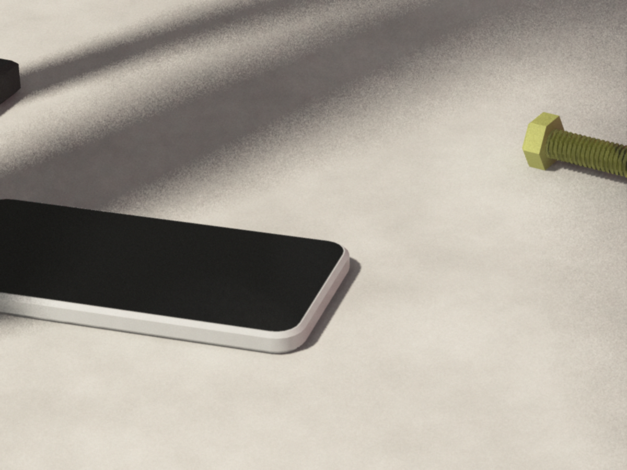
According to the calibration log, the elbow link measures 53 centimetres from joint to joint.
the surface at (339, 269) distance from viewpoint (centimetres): 81
